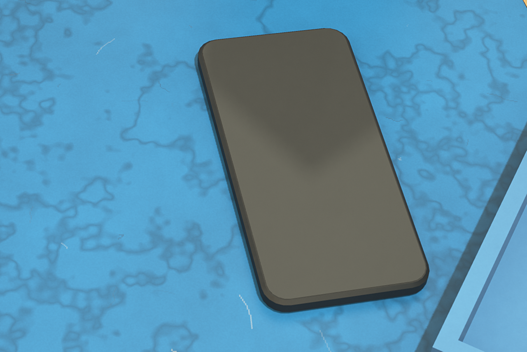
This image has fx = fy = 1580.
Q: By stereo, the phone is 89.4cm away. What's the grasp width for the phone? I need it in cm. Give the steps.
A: Distance = 89.4 cm (as stated)
Opposite edges: (232, 189), (386, 146)
Apparent size = √((386 - 232)² + (189 - 146)²) = 160 px
Physical size = distance · apparent size / focal length = 89.4 · 160 / 1580 = 9.1 cm
